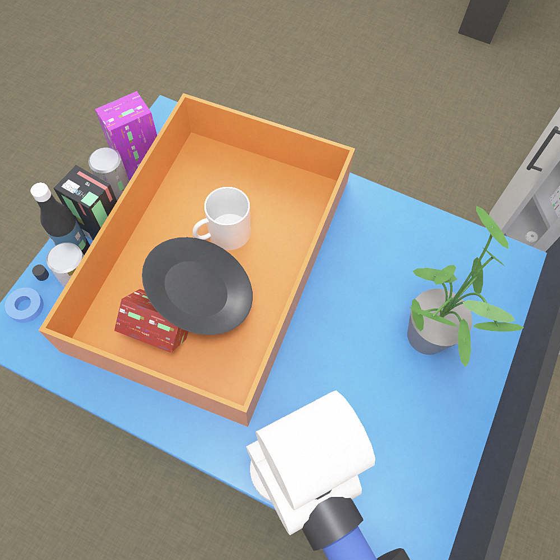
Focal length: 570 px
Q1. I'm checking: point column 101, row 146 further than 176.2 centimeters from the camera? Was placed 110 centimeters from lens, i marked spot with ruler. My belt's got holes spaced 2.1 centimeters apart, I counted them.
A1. No

